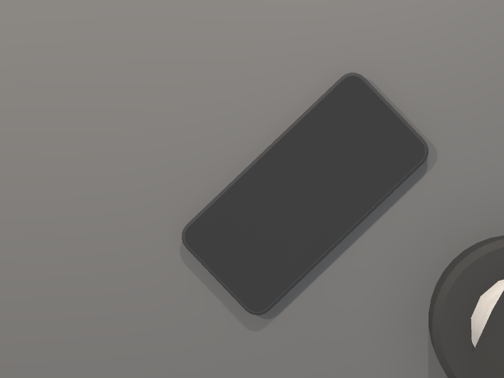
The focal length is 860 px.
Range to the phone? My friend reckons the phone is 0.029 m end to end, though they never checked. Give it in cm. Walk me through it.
Actual span ≈ 14.2 cm
Opposite edges: (215, 279), (393, 109)
Apparent span = √((393 - 215)² + (279 - 109)²) = 246 px
Depth = focal length × actual span / apparent span = 860 × 14.2 / 246 = 49.6 cm
